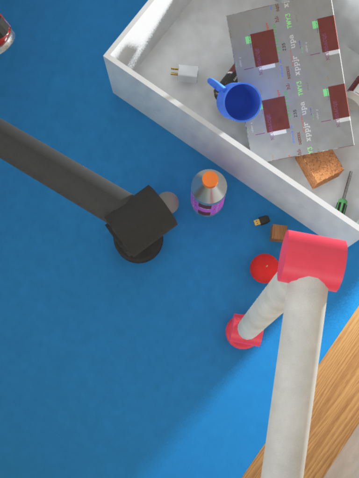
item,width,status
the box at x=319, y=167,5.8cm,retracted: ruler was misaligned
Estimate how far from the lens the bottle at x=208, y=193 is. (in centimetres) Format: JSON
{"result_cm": 118.4}
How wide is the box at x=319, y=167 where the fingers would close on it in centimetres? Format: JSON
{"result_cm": 7.4}
